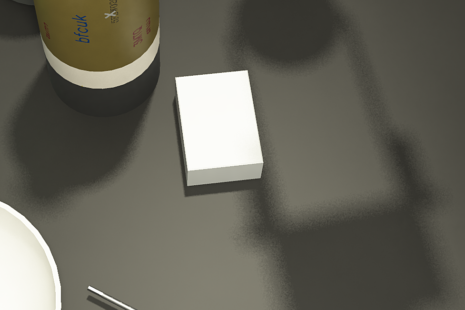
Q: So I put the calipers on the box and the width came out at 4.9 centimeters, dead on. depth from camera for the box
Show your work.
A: True size ≈ 4.9 cm, as given
Endpoints: (180, 132), (256, 122)
Apparent size = √((256 − 180)² + (132 − 122)²) = 77 px
Focal length ≈ 1050 px
Distance from the camera = focal length × true size / apparent size = 1050 × 4.9 / 77 = 66.8 cm
